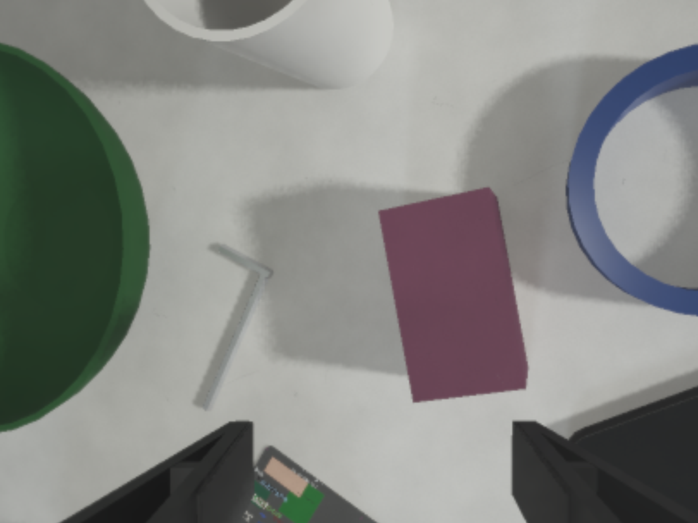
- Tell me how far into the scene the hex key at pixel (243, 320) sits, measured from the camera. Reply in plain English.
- 27.8 cm or so.
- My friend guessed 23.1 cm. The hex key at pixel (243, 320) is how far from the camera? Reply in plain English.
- About 27.8 cm.
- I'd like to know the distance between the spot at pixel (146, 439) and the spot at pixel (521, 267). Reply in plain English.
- approx 19.9 cm
